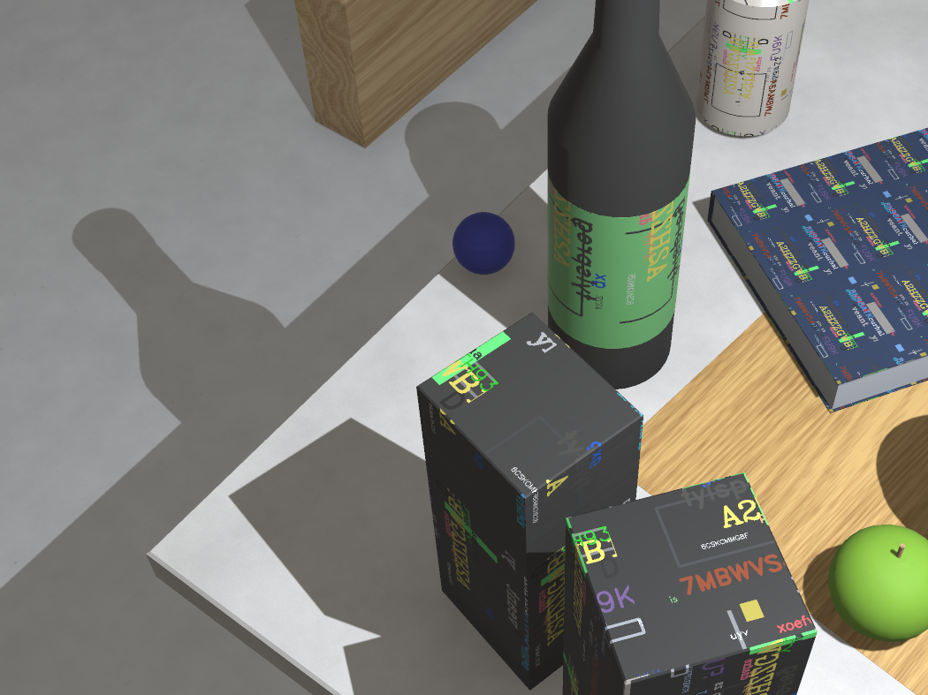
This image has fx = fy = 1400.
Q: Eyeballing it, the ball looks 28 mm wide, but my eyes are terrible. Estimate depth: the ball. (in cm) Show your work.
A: Real span ≈ 3.9 cm
Opposite edges: (452, 243), (514, 243)
Span in the image = 514 − 452 = 62 px
Distance = focal length × real span / span in the image = 1400 × 3.9 / 62 = 88.1 cm
